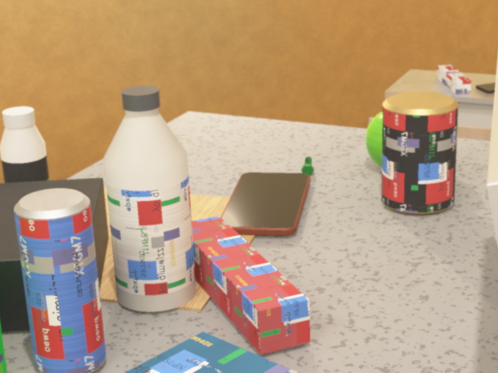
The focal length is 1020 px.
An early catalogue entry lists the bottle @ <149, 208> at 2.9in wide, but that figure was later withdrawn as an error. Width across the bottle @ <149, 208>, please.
~2.6in
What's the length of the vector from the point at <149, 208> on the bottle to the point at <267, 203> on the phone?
~9.8in
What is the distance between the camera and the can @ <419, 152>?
~39.1in
